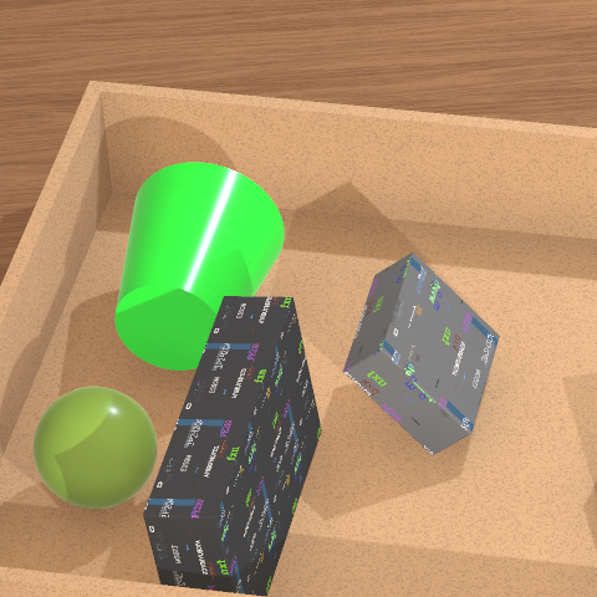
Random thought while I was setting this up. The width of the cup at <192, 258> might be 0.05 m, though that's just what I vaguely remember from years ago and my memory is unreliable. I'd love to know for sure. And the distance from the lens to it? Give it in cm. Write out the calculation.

Real size ≈ 7.7 cm
Endpoints: (126, 255), (263, 279)
Size in the image = √((263 - 126)² + (279 - 255)²) = 139 px
Focal length ≈ 4180 px
Depth = focal length × real size / size in the image = 4180 × 7.7 / 139 = 231.6 cm
